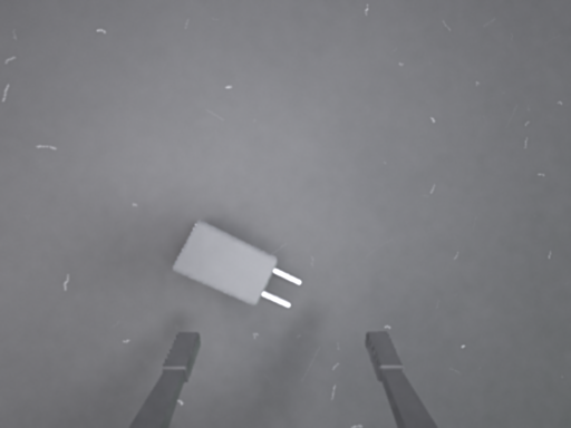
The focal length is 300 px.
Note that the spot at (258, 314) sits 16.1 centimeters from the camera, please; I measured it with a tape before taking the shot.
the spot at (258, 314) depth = 16.1 centimeters.
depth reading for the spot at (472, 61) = 20.6 centimeters.
